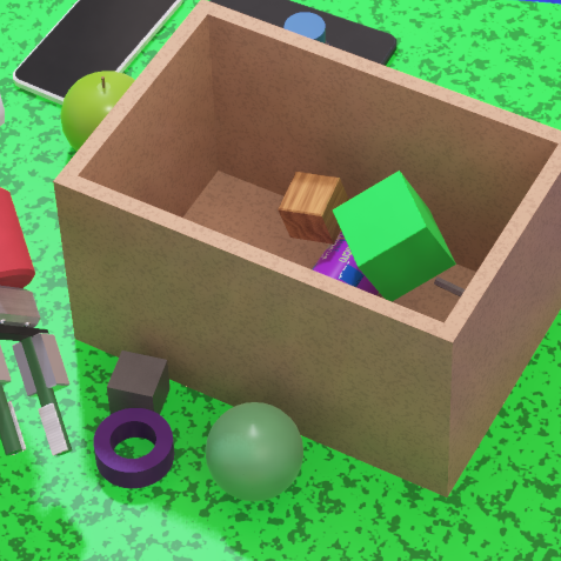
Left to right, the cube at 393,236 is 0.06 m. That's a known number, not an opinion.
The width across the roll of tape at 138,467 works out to 0.05 m.
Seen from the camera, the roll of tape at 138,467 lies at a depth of 1.7 m.
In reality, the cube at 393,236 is 0.06 m wide.
